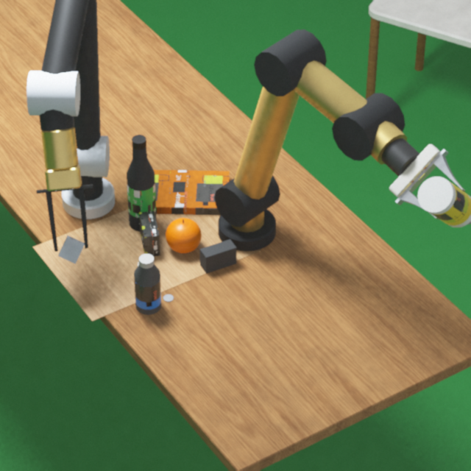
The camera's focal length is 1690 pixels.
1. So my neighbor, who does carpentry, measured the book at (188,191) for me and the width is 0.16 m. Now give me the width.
0.16 m
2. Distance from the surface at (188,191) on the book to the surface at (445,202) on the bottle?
1.01 m
